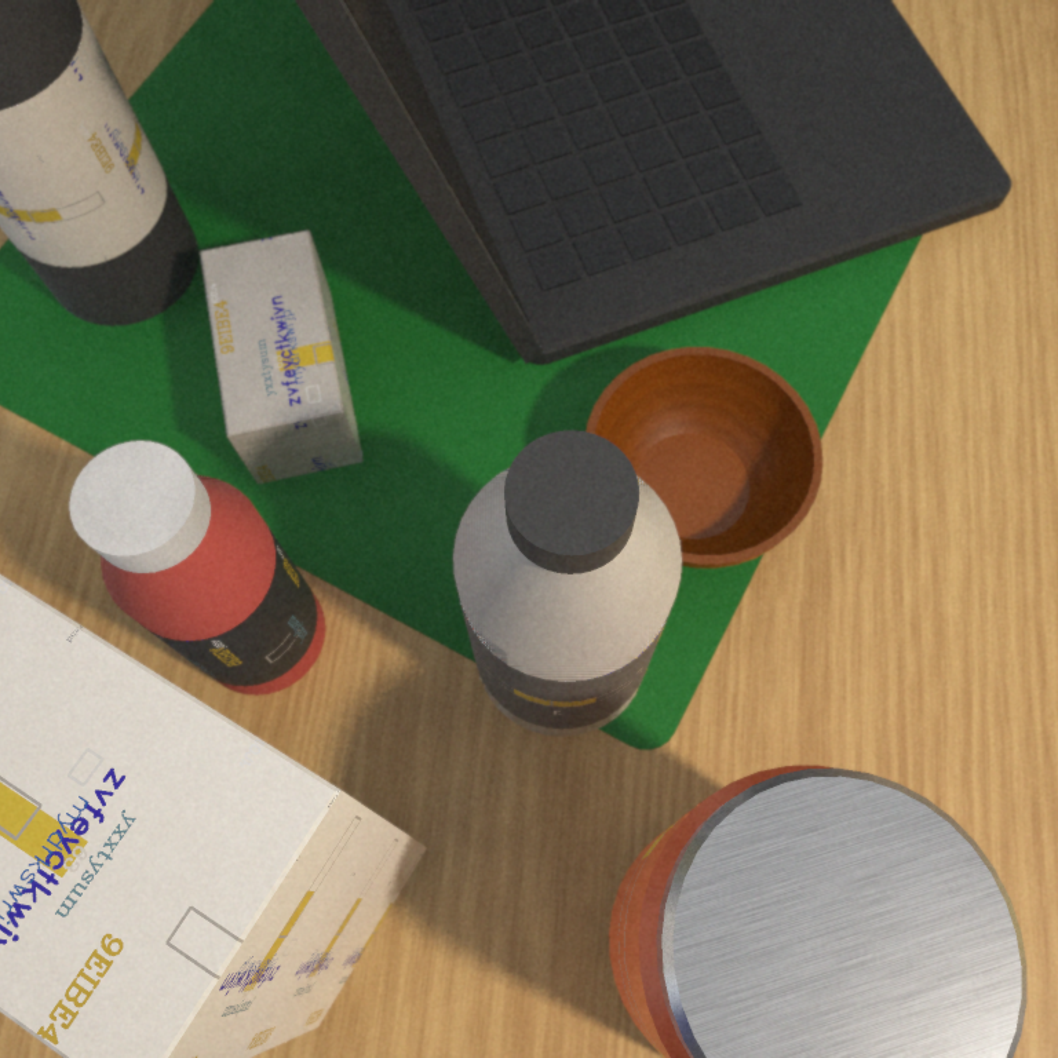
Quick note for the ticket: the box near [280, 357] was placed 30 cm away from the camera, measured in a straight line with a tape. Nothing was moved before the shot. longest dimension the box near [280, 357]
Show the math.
Depth ≈ 30.0 cm (as stated)
Endpoints: (255, 242), (300, 474)
Size in the image = √((300 - 255)² + (474 - 242)²) = 236 px
Focal length ≈ 1060 px
Actual size = depth · size in the image / focal length = 30.0 · 236 / 1060 = 6.7 cm
